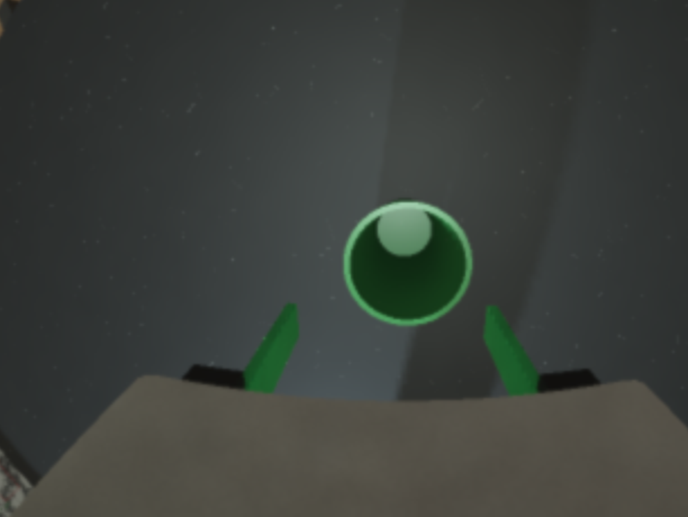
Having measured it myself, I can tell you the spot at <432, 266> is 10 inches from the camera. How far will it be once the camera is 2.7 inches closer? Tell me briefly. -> That would be 7.3 inches.
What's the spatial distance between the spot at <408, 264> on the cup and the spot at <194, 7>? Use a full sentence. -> Between the spot at <408, 264> on the cup and the spot at <194, 7>, the distance is 11.2 inches.
